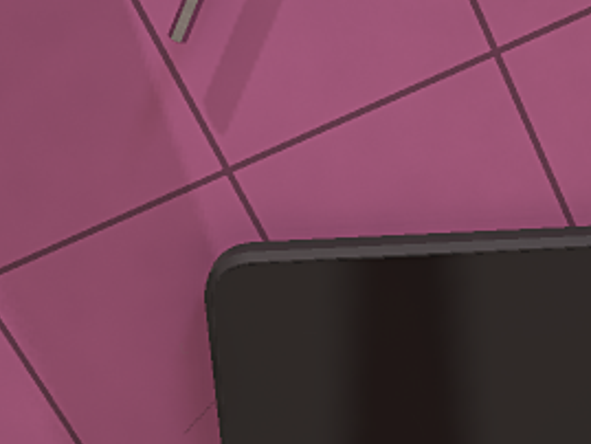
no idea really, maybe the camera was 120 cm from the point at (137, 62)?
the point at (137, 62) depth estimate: 23 cm
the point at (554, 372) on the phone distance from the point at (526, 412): 1 cm
